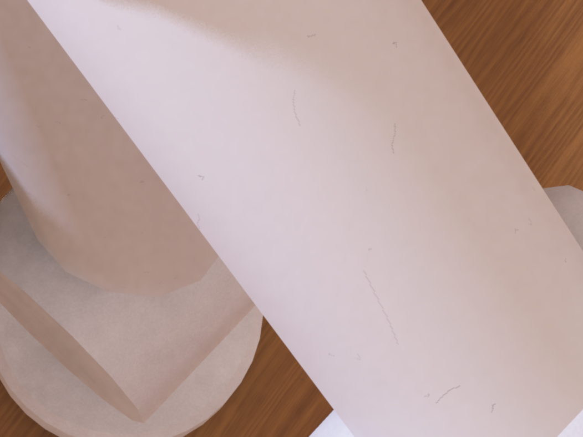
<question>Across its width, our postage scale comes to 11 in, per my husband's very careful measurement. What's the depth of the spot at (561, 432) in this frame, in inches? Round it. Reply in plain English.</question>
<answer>About 19 in.</answer>
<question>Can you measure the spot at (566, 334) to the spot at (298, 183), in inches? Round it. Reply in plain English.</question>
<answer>3 in or so.</answer>
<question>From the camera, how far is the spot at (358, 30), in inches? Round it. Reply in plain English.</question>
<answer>17 in.</answer>
